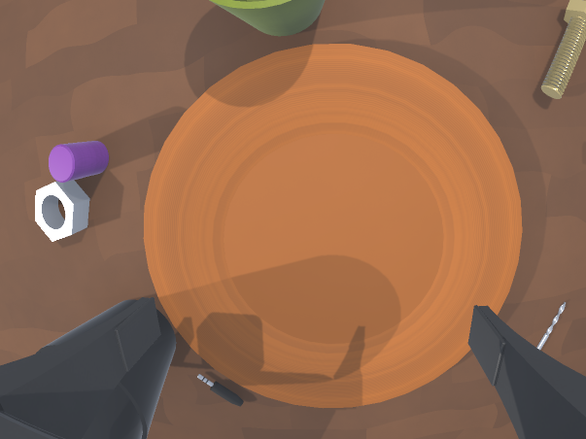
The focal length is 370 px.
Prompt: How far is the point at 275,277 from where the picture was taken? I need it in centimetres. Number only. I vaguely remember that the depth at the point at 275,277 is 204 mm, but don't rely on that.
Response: 23.7

